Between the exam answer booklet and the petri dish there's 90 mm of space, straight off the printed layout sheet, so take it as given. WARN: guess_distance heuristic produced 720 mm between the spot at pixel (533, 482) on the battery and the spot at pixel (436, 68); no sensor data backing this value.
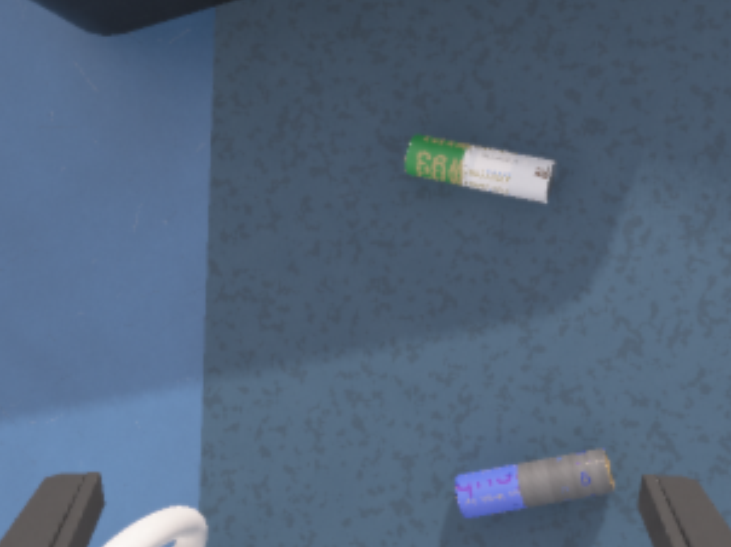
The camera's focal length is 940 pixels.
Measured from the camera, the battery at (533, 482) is 303 mm away.
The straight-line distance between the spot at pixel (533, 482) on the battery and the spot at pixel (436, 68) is 148 mm.
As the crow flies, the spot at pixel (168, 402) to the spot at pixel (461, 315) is 117 mm.
